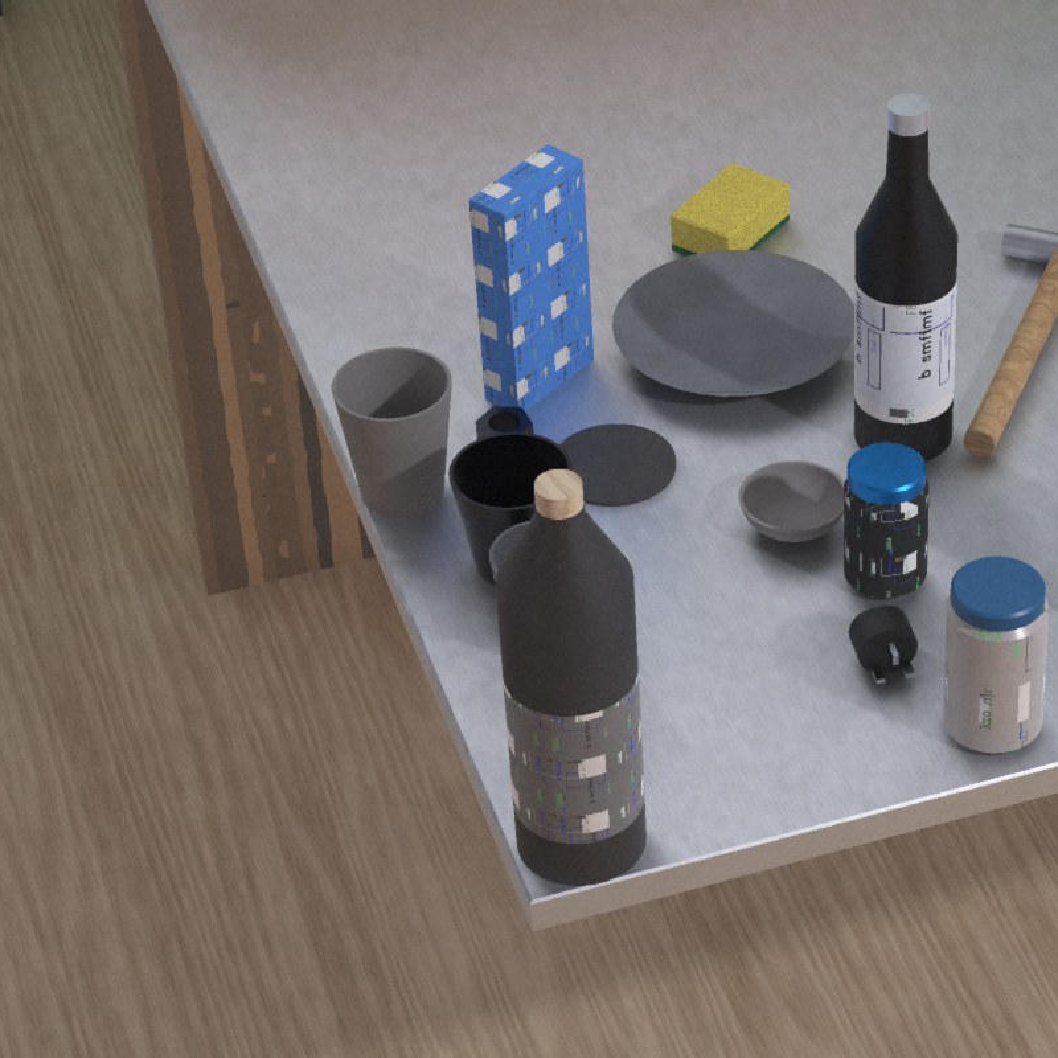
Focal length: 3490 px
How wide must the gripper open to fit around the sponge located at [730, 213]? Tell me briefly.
Around 0.07 meters across.

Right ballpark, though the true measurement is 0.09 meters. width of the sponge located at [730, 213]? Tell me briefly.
0.09 meters wide.

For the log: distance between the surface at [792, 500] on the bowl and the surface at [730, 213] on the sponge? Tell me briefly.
It comes to 0.44 meters.

